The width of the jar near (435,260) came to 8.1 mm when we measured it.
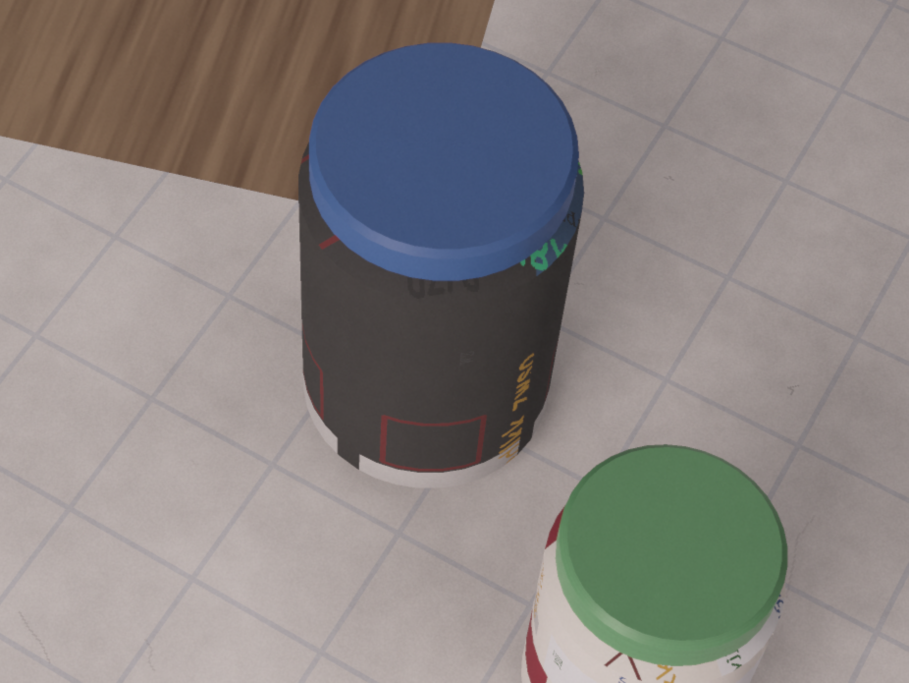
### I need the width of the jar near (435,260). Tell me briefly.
Roughly 8.1cm. The 8.1 mm figure must have the wrong number or unit.

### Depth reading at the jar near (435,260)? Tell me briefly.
The depth is 55.7cm.

